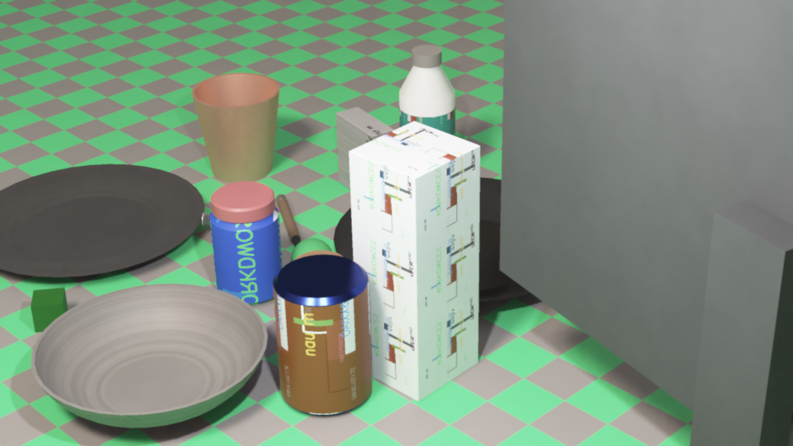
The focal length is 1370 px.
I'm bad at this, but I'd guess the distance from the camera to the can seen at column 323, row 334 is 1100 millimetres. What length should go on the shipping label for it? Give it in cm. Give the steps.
Distance ≈ 107.7 cm
Endpoints: (319, 255), (326, 415)
Size in pixels = √((326 - 319)² + (415 - 255)²) = 160 px
True size = distance × size in pixels / focal length = 107.7 × 160 / 1370 = 12.6 cm
